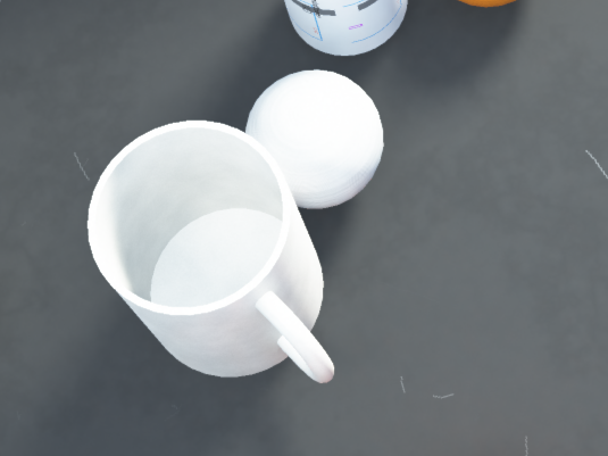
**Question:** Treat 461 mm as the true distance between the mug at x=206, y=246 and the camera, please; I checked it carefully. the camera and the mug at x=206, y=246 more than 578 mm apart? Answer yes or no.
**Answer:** No

